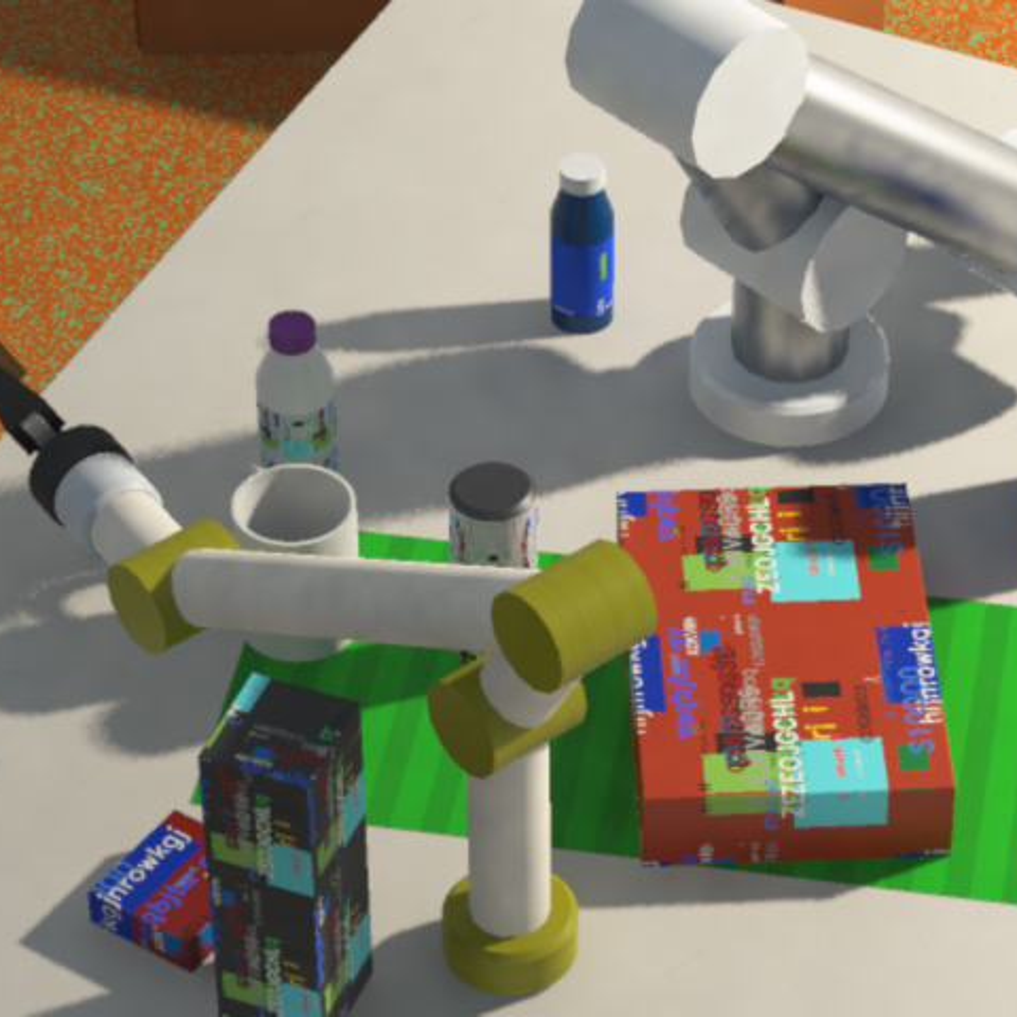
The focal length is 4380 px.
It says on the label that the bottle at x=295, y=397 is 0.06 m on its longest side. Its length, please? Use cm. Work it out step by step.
Physical size = 6.0 cm (given)
Answer: 6.0 cm
